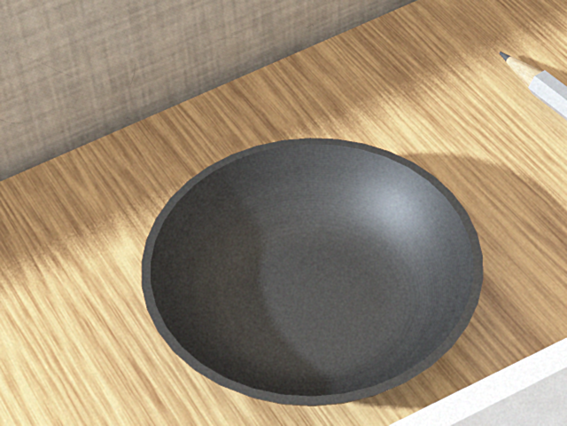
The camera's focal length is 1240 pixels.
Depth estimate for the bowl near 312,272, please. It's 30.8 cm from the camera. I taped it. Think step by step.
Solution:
Distance from the camera ≈ 30.8 cm (your figure)
So the depth is 30.8 cm.
